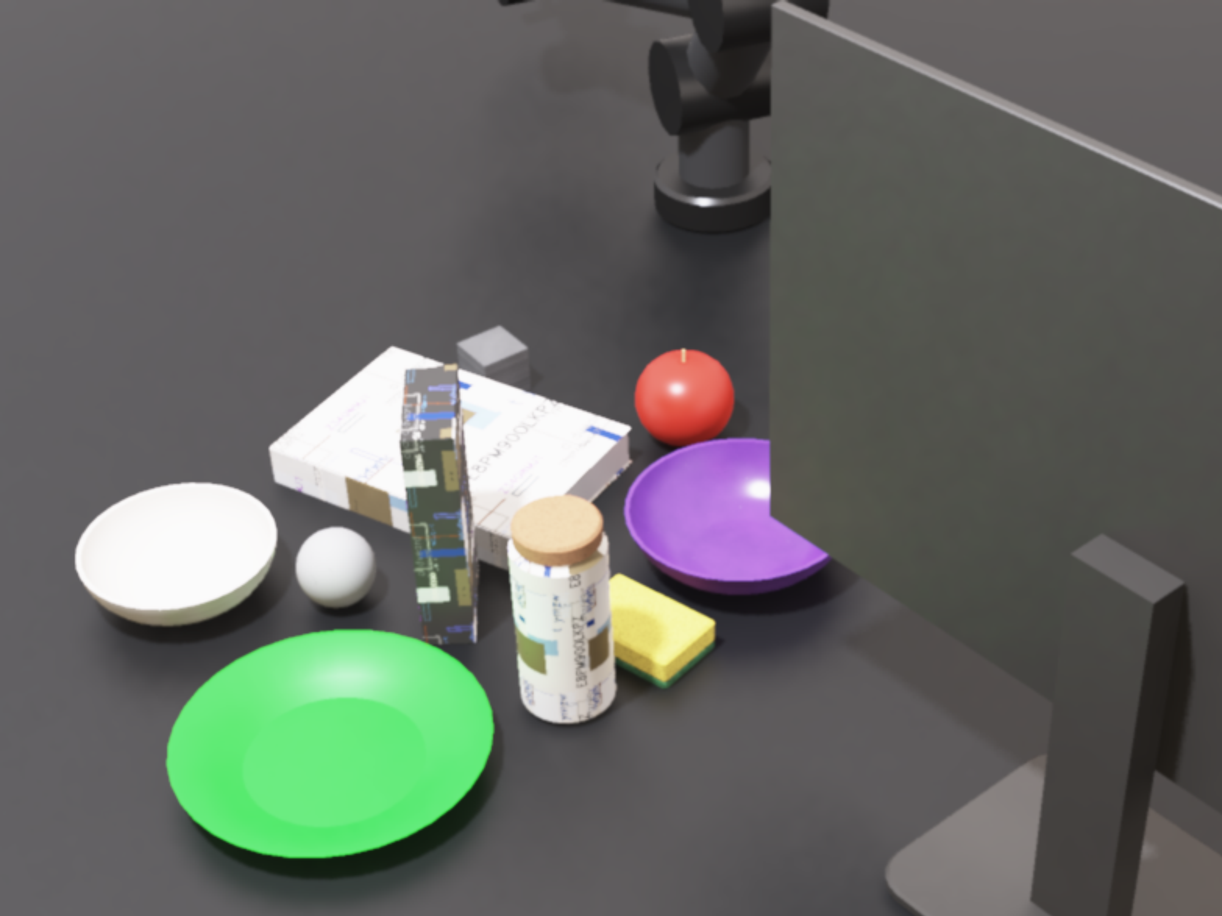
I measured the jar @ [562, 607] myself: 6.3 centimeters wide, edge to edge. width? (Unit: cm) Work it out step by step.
Real size = 6.3 cm (given)
So the width is 6.3 cm.
